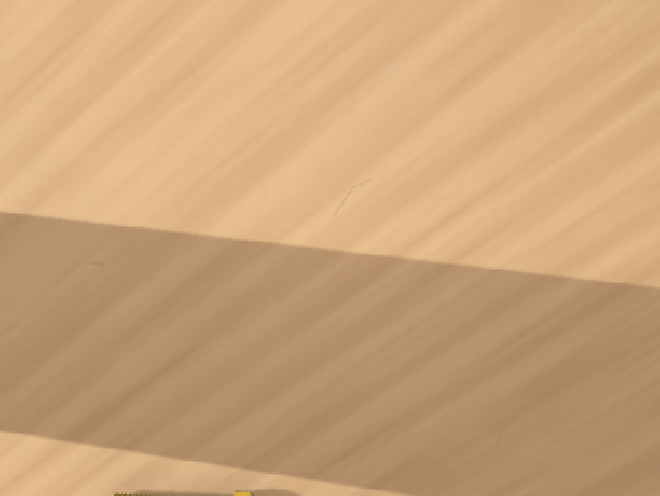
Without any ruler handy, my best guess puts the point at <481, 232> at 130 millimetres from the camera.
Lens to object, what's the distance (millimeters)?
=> 162 mm.
